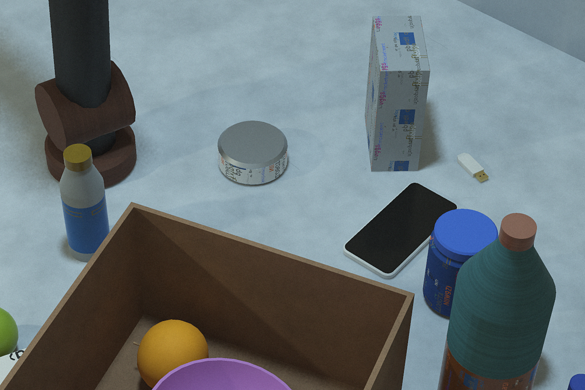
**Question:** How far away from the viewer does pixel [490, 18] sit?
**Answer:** 177.6 cm

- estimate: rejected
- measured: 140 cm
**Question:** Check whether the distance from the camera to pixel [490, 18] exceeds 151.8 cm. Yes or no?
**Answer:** No

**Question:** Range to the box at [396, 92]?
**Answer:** 115.4 cm

